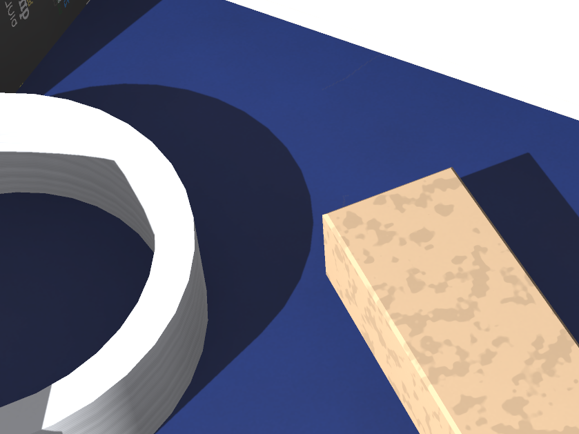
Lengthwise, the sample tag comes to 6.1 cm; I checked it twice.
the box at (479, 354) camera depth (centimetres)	24.5
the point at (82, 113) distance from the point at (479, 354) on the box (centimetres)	10.3
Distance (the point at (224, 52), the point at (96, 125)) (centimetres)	5.9
